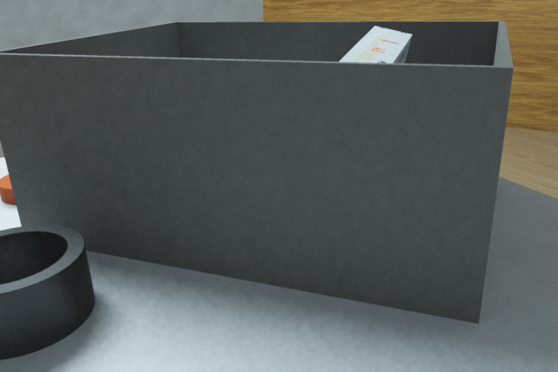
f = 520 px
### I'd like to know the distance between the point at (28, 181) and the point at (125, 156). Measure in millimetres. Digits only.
113

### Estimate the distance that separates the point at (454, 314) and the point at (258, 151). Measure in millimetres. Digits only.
174

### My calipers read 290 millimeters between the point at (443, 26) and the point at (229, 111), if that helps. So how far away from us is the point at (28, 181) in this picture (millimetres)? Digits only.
416

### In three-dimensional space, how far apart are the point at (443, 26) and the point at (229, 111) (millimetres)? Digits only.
290

